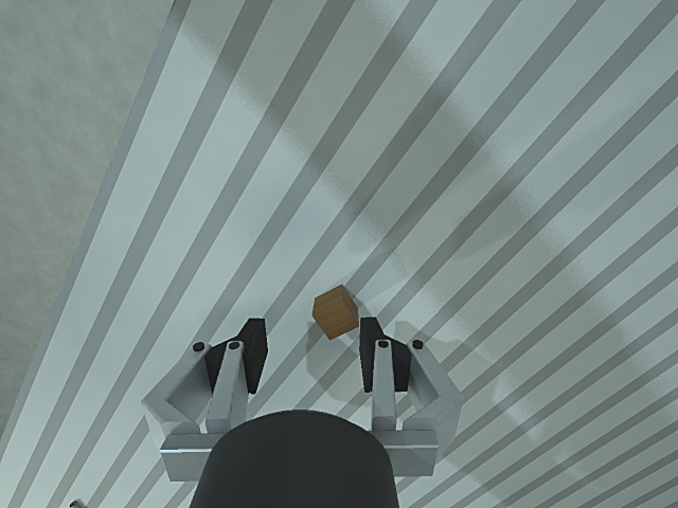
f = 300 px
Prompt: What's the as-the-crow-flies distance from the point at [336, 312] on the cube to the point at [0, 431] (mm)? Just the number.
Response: 2045

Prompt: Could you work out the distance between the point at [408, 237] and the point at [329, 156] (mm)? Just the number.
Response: 63

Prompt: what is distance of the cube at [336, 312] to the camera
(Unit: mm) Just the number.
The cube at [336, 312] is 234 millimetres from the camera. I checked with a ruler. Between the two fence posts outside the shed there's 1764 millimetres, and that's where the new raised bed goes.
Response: 234

